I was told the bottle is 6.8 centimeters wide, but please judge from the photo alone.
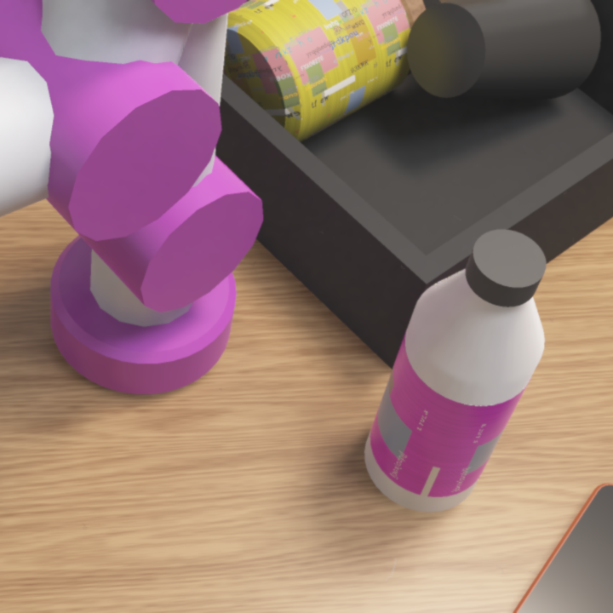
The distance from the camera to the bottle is 55.4 centimeters.
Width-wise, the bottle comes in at 5.6 centimeters.
